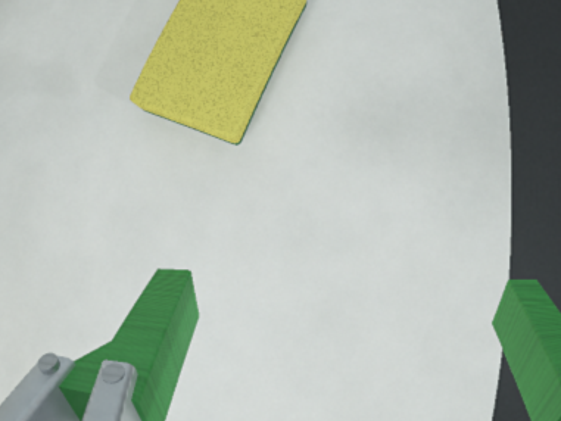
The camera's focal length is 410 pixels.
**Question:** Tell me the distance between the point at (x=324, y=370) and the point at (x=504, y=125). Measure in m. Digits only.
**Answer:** 0.186

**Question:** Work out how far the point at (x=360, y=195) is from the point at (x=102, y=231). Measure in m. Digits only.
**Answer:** 0.153

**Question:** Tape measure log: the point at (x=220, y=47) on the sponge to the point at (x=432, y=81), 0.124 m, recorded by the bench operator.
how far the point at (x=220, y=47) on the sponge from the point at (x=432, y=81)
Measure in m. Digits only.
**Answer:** 0.124

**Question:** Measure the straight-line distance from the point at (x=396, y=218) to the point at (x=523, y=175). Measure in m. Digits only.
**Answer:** 1.008

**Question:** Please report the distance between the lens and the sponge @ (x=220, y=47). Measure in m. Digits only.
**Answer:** 0.202

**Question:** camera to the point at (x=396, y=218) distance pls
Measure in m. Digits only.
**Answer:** 0.222

